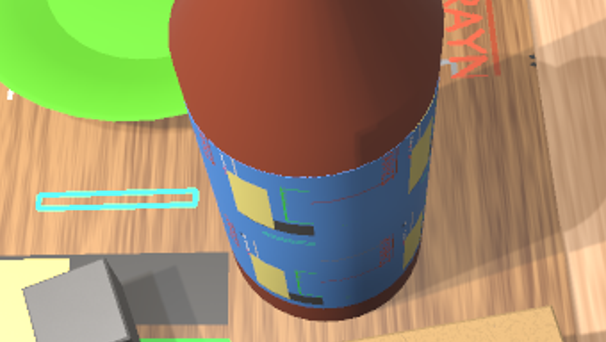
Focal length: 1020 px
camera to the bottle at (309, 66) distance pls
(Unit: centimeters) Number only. 23.2
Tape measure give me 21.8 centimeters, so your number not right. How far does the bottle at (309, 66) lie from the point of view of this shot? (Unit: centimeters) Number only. 21.8
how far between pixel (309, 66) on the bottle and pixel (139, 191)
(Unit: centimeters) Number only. 16.6
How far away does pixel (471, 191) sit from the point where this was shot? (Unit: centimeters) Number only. 36.3
